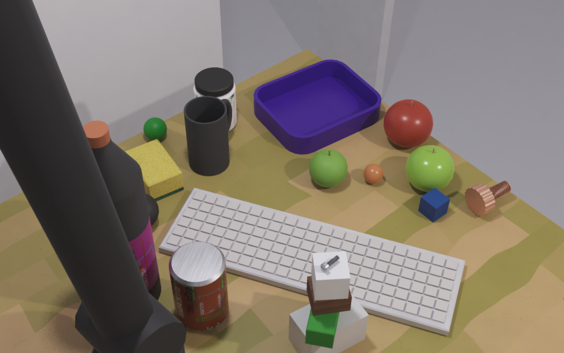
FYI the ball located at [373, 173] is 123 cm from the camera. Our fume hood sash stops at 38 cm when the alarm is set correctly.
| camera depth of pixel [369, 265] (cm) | 111 |
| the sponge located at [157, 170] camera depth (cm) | 121 |
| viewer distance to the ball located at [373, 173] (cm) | 123 |
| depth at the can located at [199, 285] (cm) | 98 |
